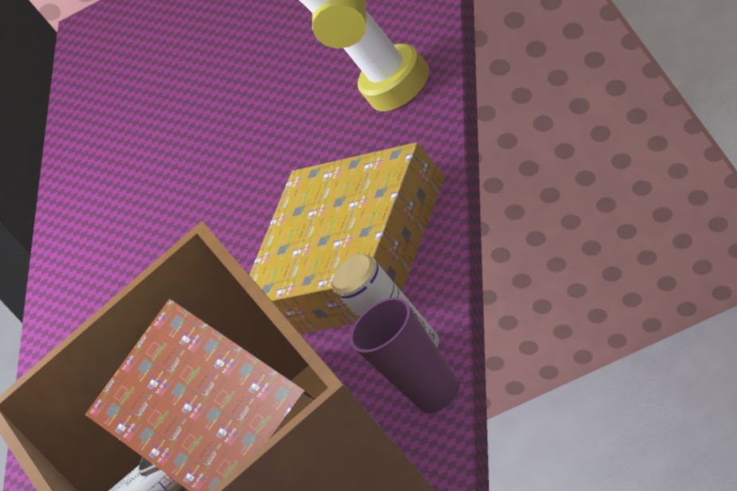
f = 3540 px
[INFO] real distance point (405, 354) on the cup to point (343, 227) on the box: 0.31 metres
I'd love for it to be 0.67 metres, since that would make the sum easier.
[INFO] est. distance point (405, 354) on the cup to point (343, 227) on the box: 0.31 metres
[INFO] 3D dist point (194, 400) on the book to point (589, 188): 1.42 metres
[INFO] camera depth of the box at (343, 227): 3.83 metres
